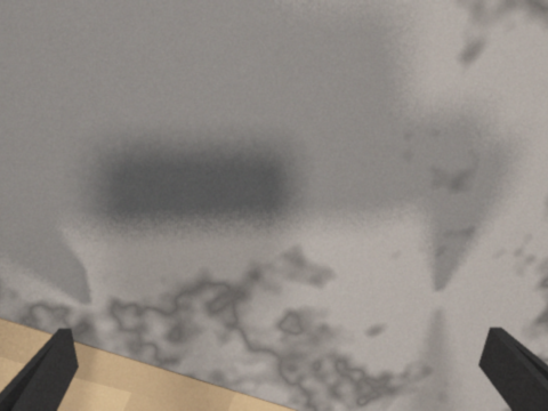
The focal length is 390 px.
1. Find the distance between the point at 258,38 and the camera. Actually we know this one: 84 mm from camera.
84 mm
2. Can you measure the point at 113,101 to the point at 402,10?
66 mm
